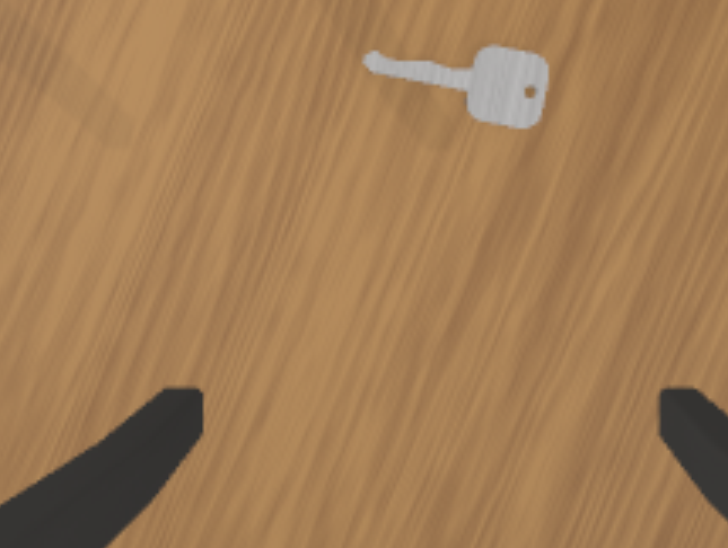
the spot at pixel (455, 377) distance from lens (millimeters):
231
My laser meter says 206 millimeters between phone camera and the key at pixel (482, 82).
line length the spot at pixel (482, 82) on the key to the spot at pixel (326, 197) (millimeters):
61
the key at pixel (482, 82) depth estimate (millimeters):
206
